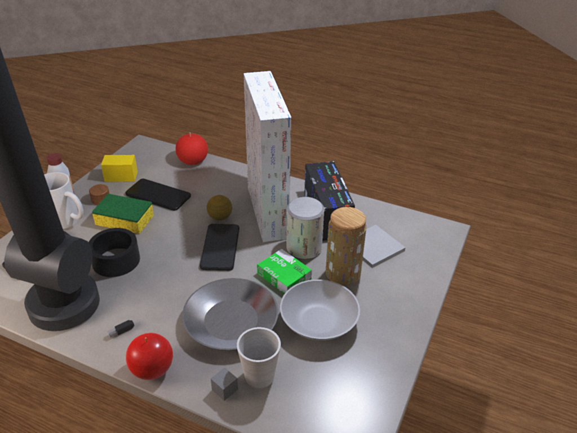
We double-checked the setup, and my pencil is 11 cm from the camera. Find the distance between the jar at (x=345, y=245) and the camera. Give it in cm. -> 107.9 cm.
